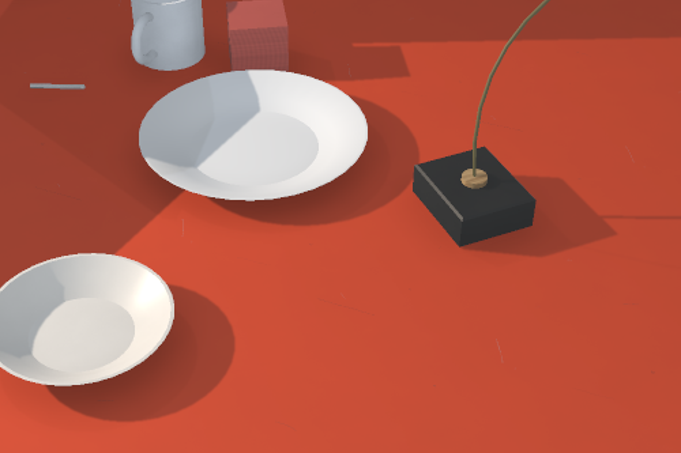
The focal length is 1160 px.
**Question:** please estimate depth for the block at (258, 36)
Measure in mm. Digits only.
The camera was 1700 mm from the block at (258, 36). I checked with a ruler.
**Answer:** 1700

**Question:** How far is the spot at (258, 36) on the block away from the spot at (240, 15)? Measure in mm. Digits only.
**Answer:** 48

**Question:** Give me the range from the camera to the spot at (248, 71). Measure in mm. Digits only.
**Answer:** 1698

